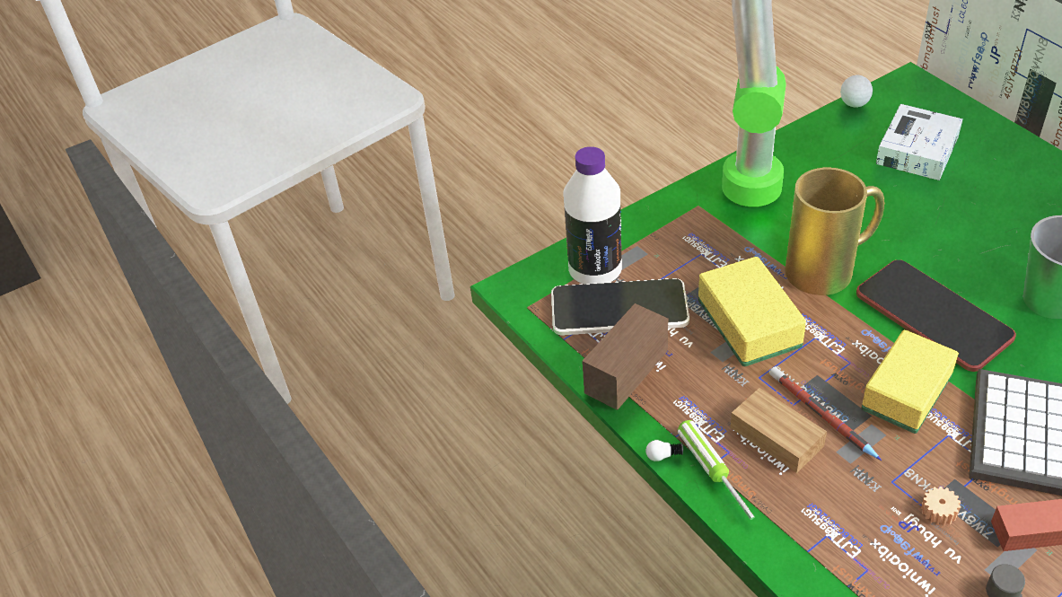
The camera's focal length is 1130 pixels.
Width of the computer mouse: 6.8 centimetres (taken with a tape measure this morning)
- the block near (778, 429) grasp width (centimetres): 5
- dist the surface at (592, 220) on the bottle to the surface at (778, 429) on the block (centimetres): 29
